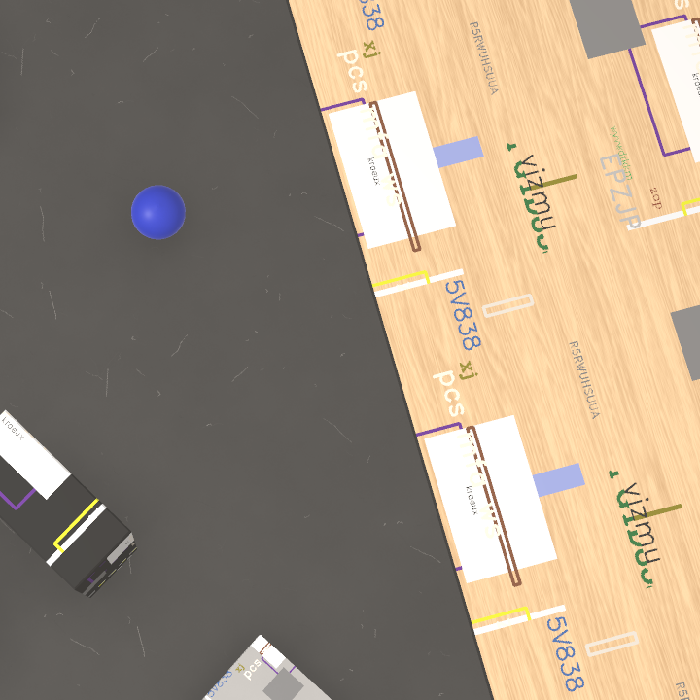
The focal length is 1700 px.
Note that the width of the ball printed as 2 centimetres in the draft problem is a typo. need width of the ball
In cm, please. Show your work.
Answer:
Distance ≈ 96.7 cm
Endpoints: (131, 211), (185, 211)
Apparent size = 185 - 131 = 54 px
True size = distance × apparent size / focal length = 96.7 × 54 / 1700 = 3.1 cm
